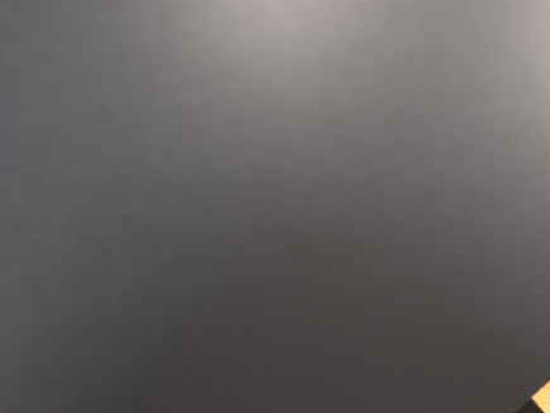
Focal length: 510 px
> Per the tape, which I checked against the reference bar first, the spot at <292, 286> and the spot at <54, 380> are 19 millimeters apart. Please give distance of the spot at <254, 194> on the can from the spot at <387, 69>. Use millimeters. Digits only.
9
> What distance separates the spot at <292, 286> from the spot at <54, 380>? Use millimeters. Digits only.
19
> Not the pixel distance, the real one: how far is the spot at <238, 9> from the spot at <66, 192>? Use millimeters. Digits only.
14
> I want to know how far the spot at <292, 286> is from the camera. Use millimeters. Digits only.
31
